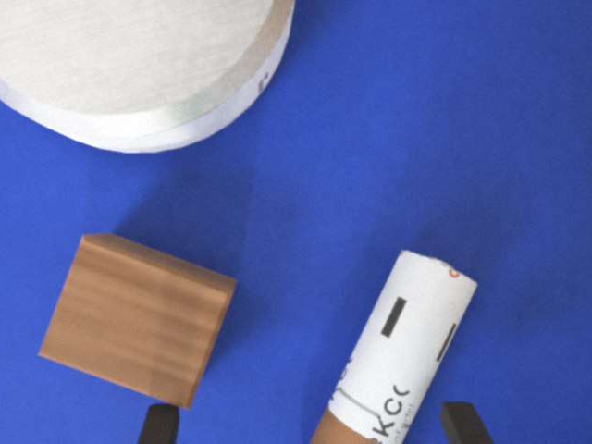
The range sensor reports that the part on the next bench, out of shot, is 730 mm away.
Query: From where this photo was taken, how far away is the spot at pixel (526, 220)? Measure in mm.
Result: 159 mm.
